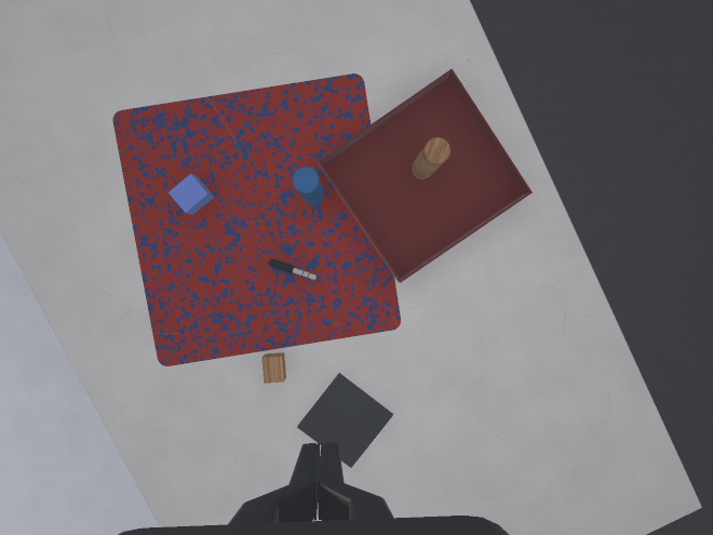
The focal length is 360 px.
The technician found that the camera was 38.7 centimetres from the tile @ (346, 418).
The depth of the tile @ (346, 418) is 38.7 centimetres.
